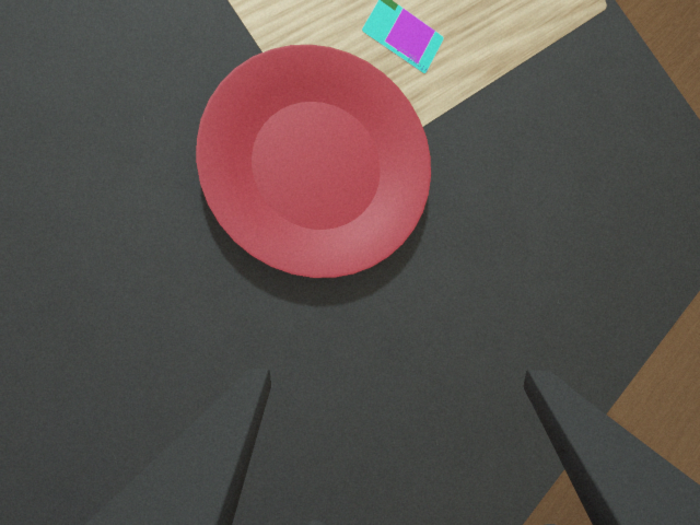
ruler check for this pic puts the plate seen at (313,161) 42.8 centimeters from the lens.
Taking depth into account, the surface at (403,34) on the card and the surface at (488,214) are 22.7 centimeters apart.
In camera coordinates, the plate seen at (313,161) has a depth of 42.8 centimeters.
